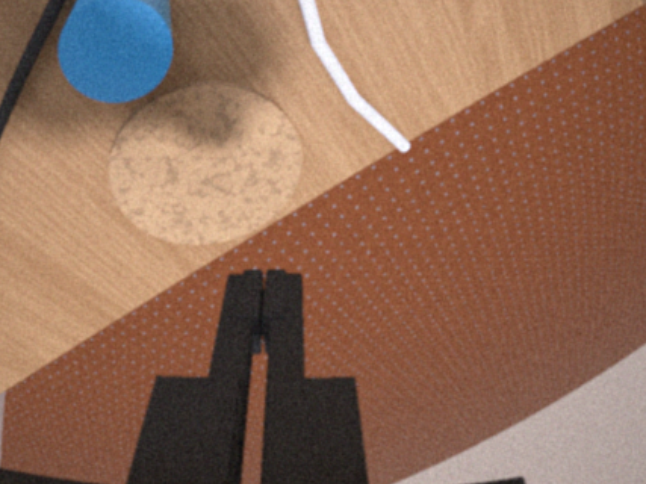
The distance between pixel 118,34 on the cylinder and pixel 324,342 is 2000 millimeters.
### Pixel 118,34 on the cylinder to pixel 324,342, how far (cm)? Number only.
200

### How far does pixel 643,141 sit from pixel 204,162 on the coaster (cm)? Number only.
211.8

